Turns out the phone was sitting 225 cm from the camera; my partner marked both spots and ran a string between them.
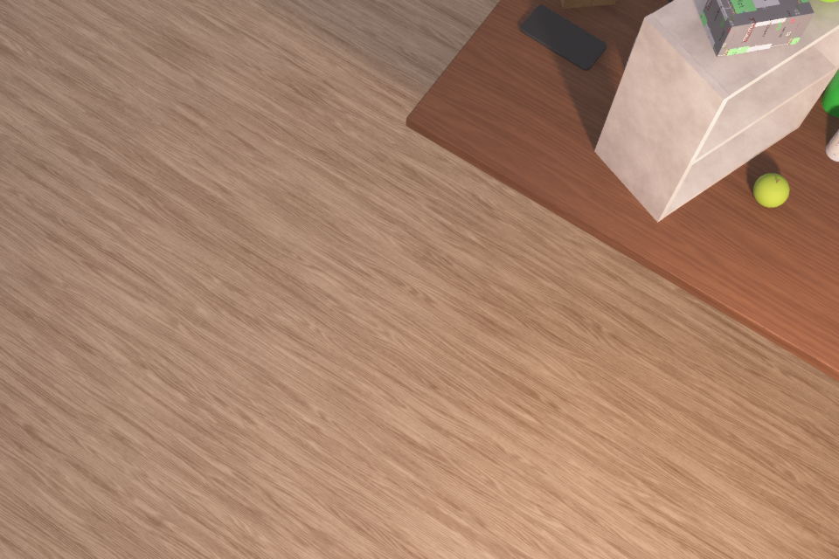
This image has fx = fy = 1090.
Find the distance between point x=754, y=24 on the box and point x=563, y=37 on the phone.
Around 62 cm
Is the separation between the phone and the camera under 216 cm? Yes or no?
No
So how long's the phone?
Around 17 cm
